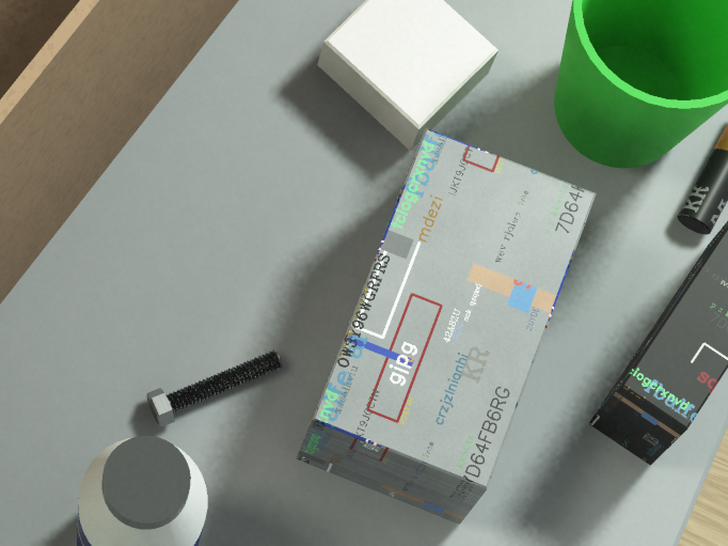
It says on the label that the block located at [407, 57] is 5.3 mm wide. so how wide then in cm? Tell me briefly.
Roughly 5.3cm. The 5.3 mm figure must have the wrong number or unit.

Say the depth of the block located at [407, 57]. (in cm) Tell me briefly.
Close to 115.5cm.

